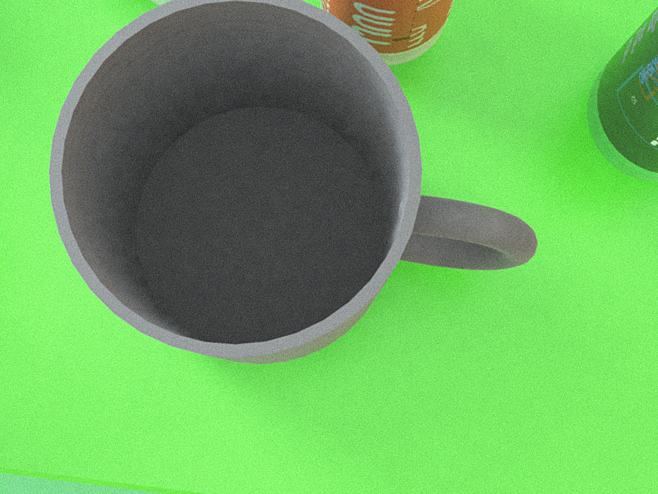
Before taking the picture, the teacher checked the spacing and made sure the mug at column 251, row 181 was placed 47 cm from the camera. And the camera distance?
47 cm
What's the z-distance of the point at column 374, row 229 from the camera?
46.8 cm
